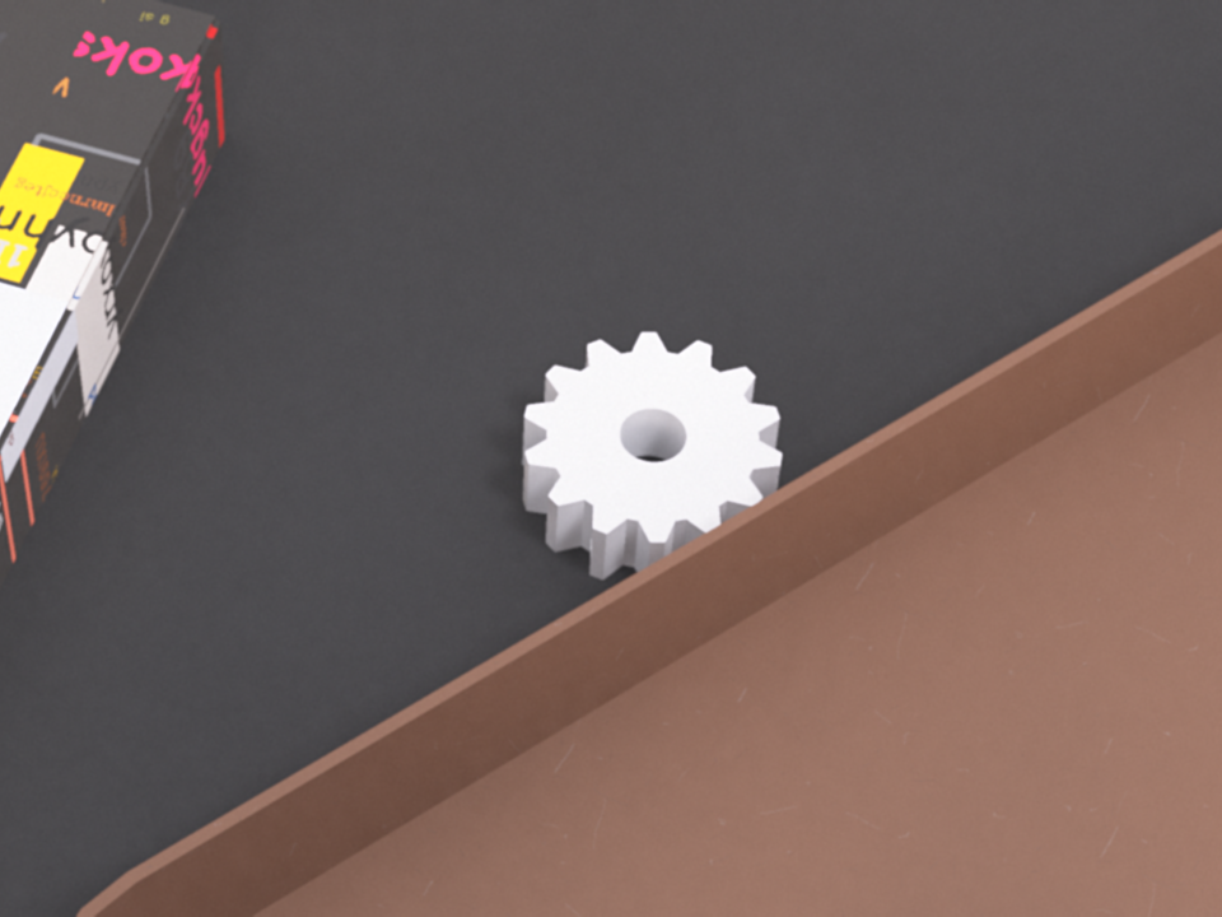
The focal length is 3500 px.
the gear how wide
4.2 centimeters.
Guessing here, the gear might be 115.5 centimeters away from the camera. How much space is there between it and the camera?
55.6 centimeters.
